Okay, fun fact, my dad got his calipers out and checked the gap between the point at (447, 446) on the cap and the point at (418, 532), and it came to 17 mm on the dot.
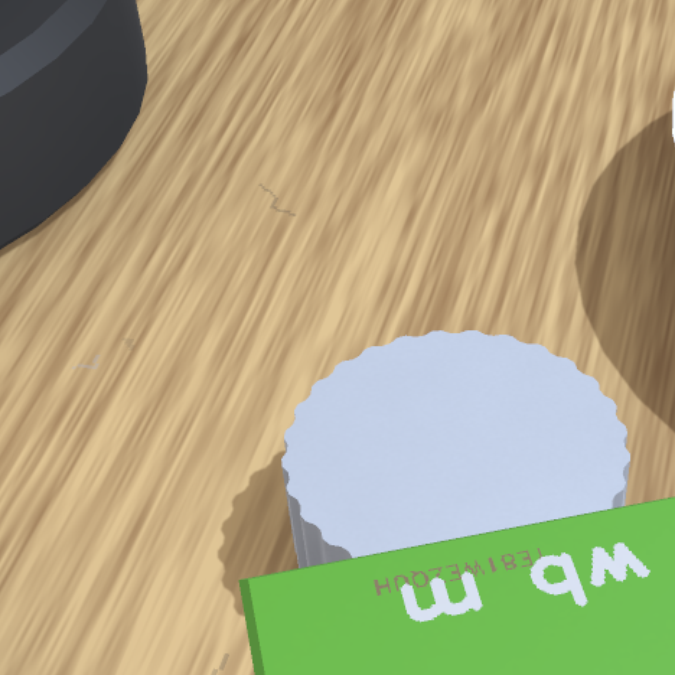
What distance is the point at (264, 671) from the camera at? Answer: About 110 mm.
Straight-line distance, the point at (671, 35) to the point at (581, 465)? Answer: About 156 mm.
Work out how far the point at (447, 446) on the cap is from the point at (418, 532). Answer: 17 mm.
